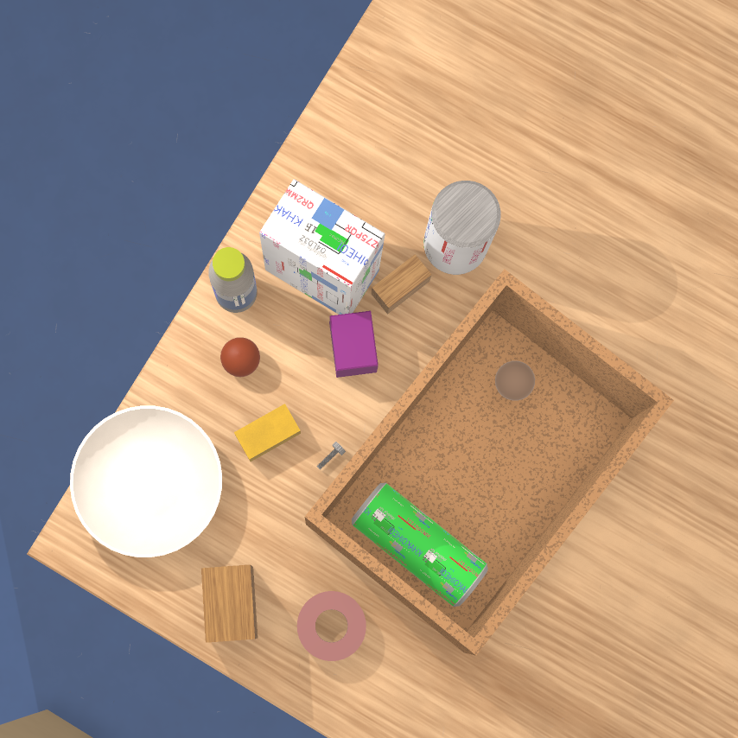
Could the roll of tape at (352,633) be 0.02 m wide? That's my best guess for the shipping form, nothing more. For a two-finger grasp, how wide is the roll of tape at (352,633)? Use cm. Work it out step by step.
Distance from the camera: about 146.7 cm
Endpoints: (297, 626), (365, 626)
Span in the image = 365 - 297 = 68 px
Focal length: about 1510 px
Actual span = distance from the camera * span in the image / focal length = 146.7 * 68 / 1510 = 6.6 cm
